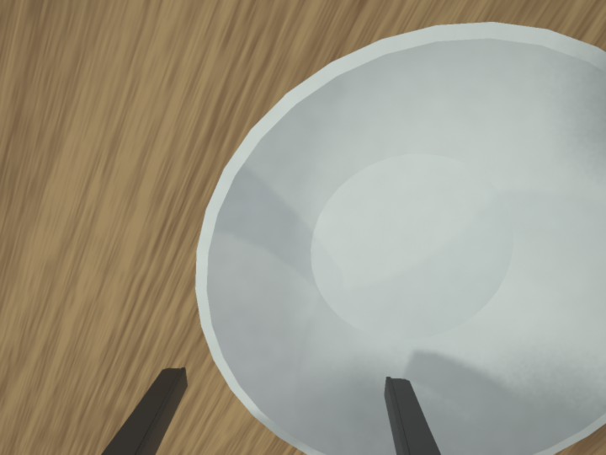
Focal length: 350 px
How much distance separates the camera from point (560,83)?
82 mm, roughly.
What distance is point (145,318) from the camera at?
Around 140 mm.
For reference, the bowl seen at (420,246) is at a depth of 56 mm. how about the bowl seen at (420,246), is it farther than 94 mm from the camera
no
